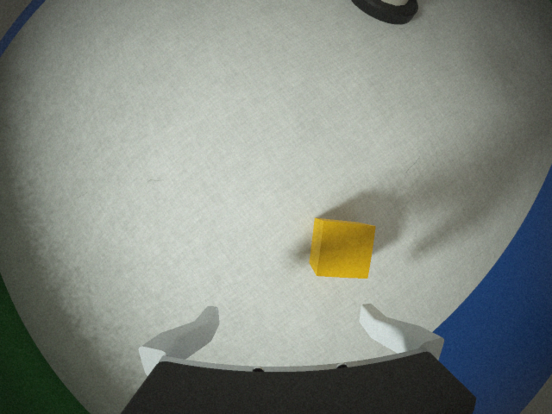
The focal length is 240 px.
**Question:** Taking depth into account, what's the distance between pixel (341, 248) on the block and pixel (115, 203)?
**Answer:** approx. 21.3 cm

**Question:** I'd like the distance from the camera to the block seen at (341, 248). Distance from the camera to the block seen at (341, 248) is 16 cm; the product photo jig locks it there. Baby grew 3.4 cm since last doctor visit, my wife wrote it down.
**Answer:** 16 cm

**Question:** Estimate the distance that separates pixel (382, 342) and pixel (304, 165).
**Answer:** approx. 14.9 cm

